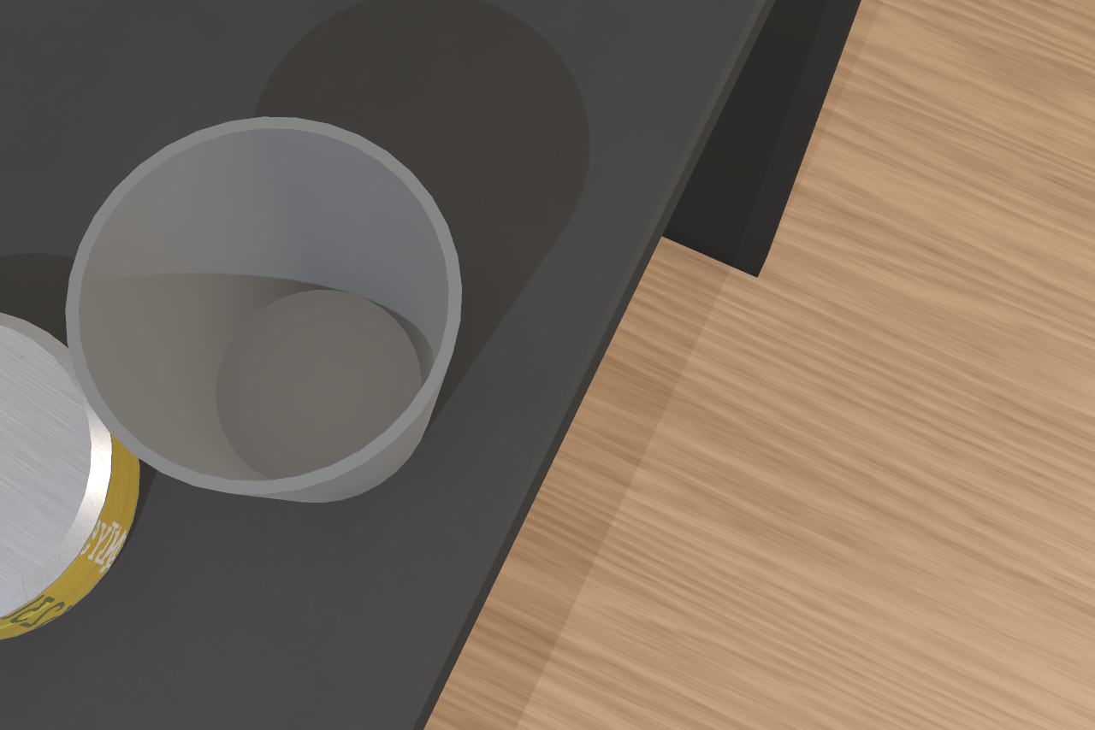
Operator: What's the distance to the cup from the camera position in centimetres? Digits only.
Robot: 43.3
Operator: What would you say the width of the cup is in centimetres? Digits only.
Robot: 9
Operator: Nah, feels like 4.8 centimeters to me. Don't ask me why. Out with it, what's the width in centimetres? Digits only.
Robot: 9
